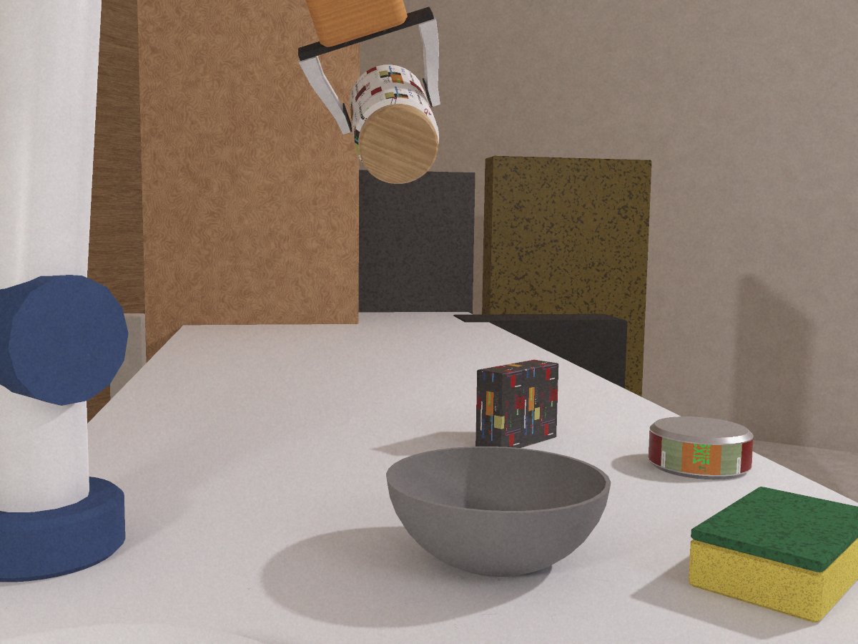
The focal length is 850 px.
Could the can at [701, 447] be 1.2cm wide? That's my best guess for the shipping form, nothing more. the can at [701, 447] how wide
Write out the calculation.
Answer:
Depth ≈ 71.3 cm
Endpoints: (648, 444), (752, 451)
Apparent size = √((752 − 648)² + (451 − 444)²) = 104 px
Real size = depth × apparent size / focal length = 71.3 × 104 / 850 = 8.7 cm
